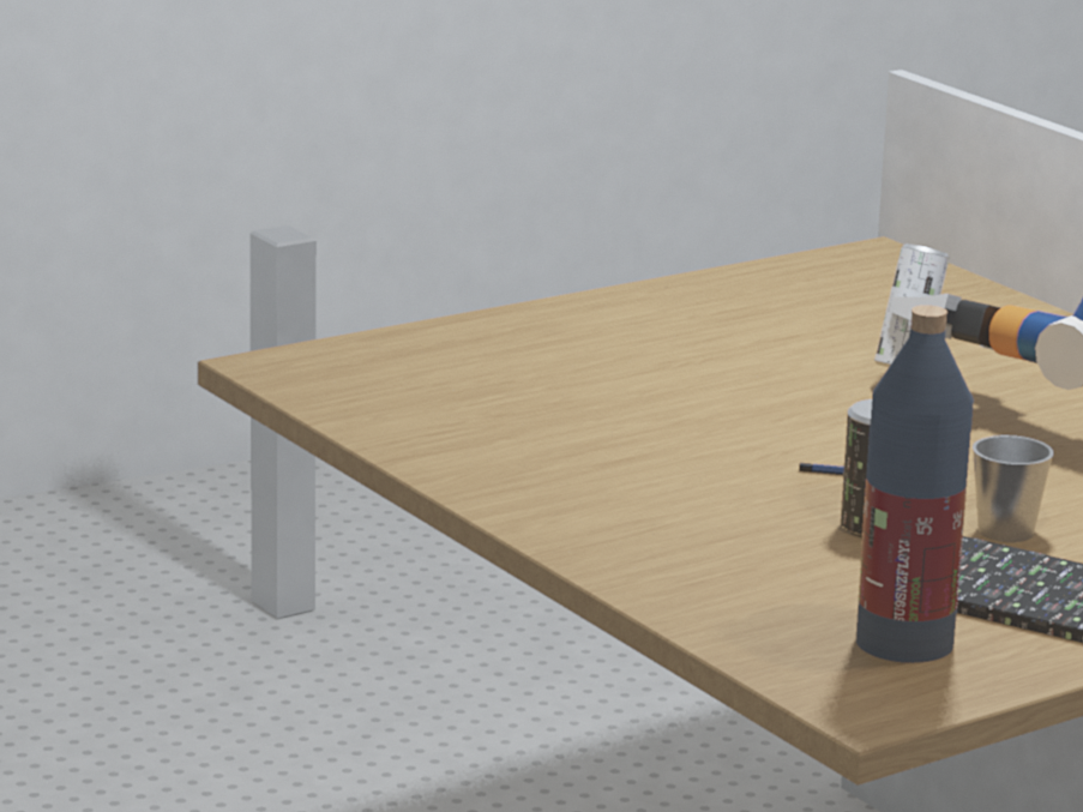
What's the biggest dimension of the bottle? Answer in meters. The true length of the bottle, not its pixel size, is 0.32 m.
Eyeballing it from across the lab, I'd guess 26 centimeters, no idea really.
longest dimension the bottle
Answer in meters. The span of the bottle along its longest direction is 0.32 m.
